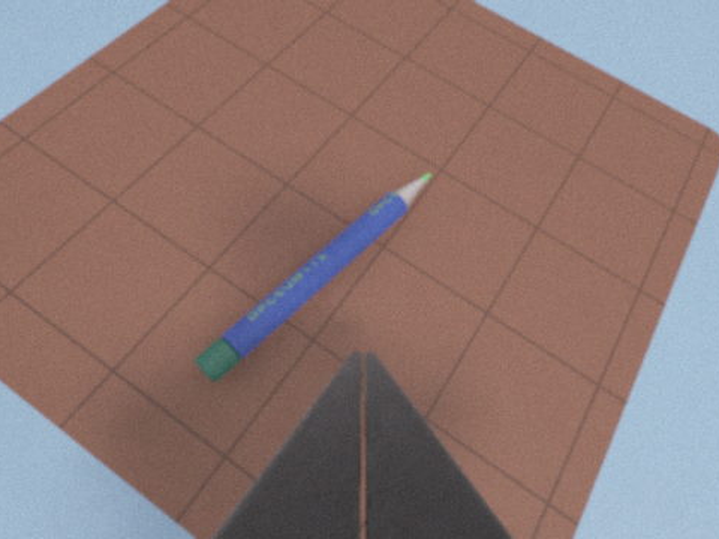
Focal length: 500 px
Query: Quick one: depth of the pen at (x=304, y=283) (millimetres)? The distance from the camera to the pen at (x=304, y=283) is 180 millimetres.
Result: 180 millimetres
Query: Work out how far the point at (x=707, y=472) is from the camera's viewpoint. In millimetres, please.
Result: 180 millimetres
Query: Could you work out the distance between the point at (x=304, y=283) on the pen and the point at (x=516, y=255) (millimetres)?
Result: 90 millimetres
